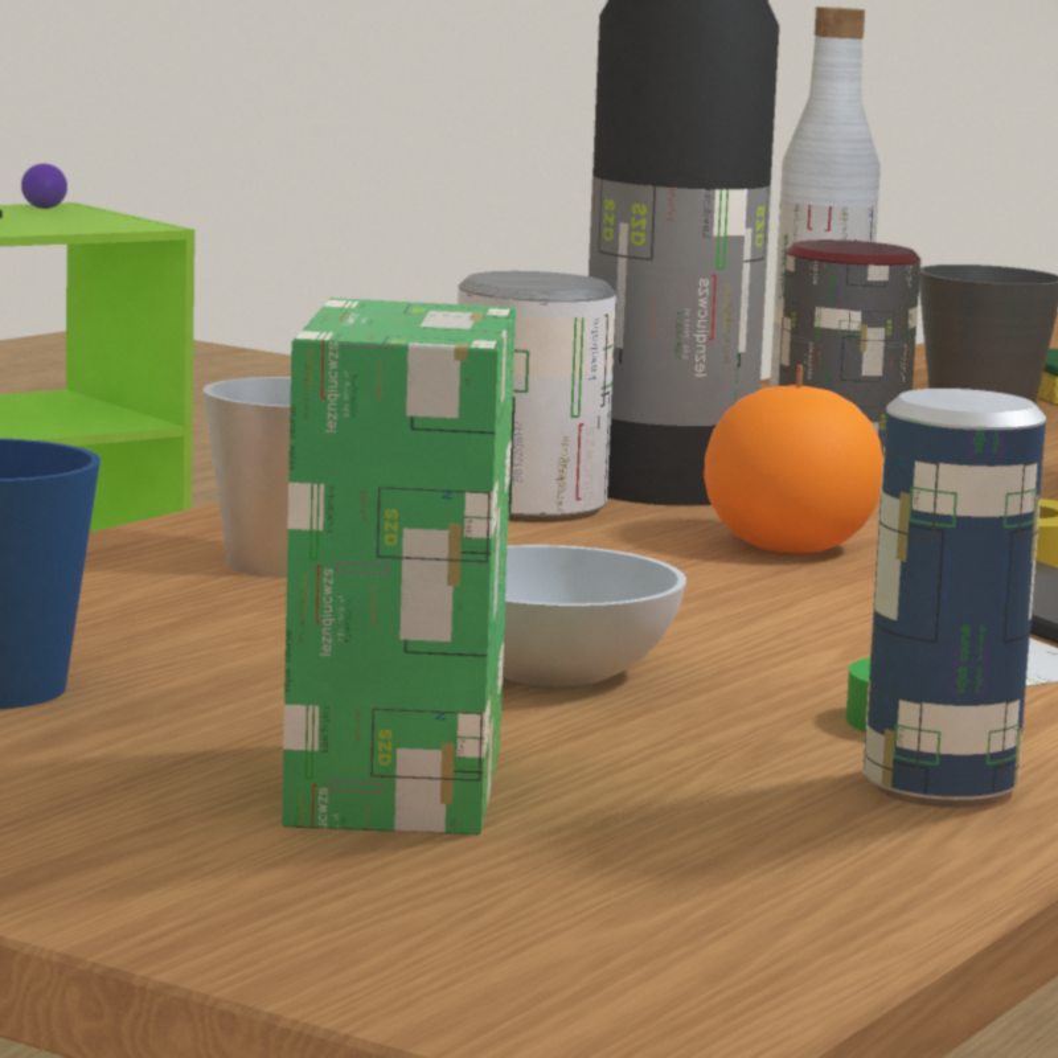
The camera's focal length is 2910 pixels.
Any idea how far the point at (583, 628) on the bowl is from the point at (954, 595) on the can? 170 millimetres
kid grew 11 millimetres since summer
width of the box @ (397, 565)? 70 millimetres
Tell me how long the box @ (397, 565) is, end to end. 171 millimetres
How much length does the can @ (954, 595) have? 138 millimetres
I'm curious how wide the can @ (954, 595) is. 52 millimetres
